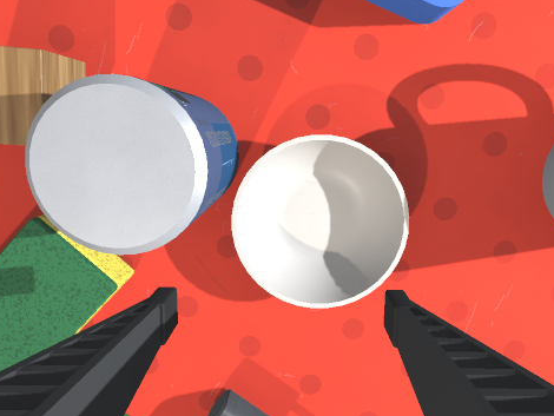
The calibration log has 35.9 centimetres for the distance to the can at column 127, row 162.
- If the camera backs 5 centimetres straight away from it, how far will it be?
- 40.9 centimetres
